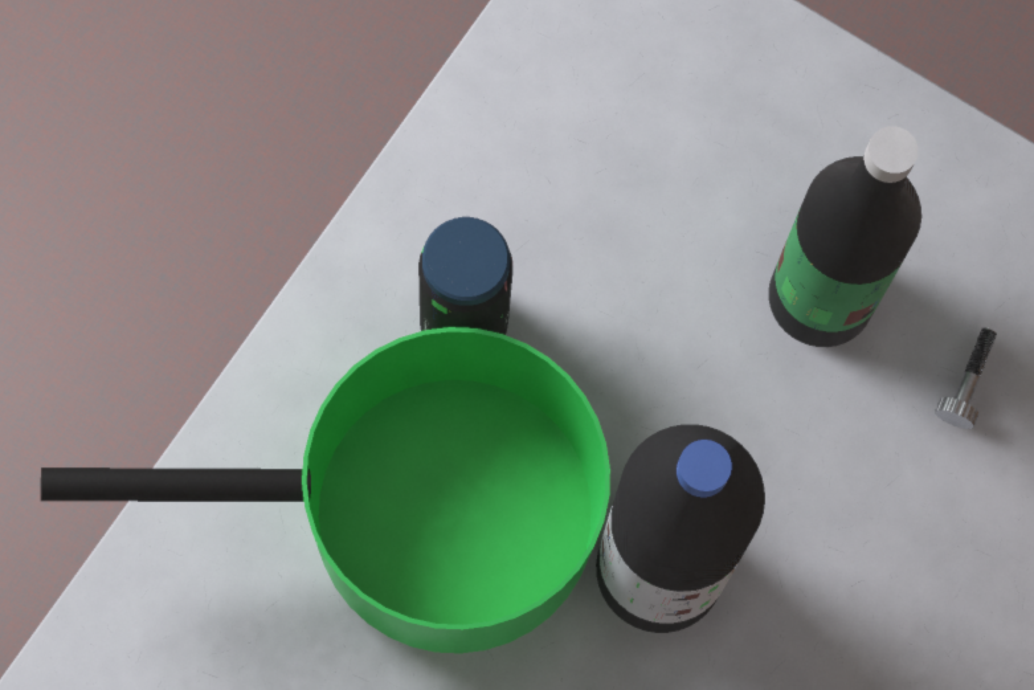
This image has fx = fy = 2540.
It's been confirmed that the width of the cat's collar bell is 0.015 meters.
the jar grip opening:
0.06 meters
